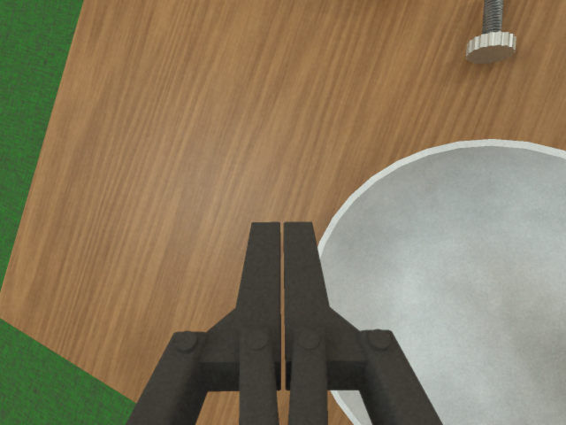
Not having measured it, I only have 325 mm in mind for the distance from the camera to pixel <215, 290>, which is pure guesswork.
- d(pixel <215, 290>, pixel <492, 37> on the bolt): 229 mm
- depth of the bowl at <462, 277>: 210 mm
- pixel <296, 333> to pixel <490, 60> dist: 208 mm
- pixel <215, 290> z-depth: 261 mm
